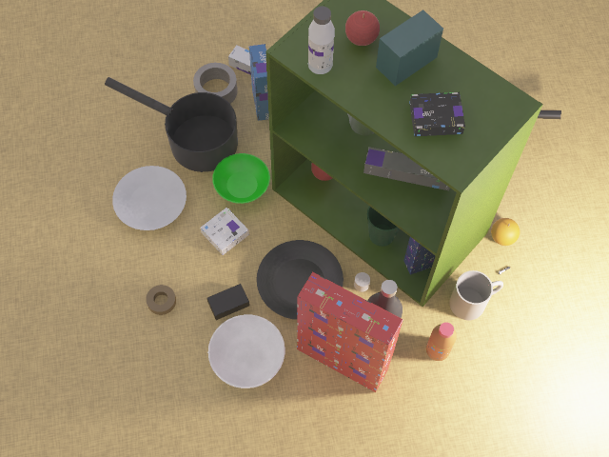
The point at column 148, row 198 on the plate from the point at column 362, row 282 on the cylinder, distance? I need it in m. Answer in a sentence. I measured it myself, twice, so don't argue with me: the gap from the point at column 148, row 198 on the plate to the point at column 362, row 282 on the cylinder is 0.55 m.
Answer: Going straight from the point at column 148, row 198 on the plate to the point at column 362, row 282 on the cylinder covers 0.55 m.
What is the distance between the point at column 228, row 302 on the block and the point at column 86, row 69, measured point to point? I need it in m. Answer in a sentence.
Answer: The distance from the point at column 228, row 302 on the block to the point at column 86, row 69 is 0.77 m.
